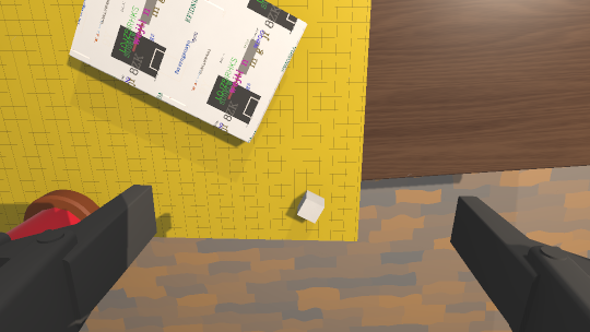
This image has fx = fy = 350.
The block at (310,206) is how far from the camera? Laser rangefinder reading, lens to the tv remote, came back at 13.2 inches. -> 15.5 inches
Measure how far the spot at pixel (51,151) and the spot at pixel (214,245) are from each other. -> 39.9 inches
